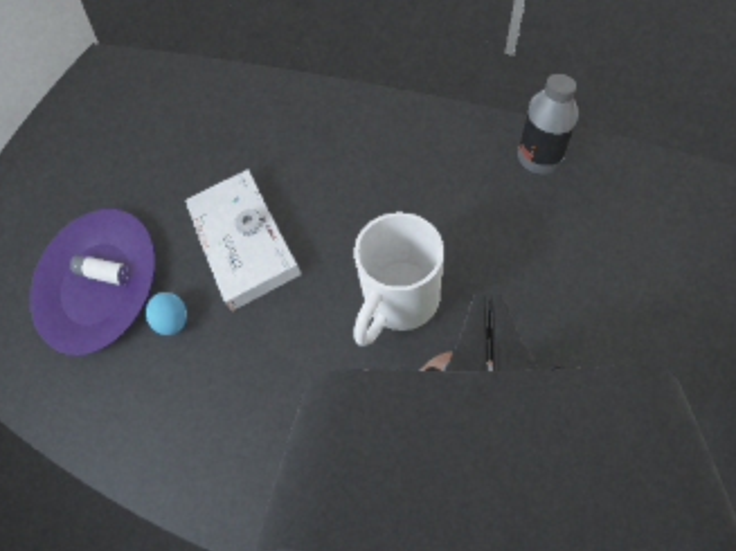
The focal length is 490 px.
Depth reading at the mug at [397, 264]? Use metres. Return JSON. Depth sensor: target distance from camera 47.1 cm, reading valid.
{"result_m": 0.471}

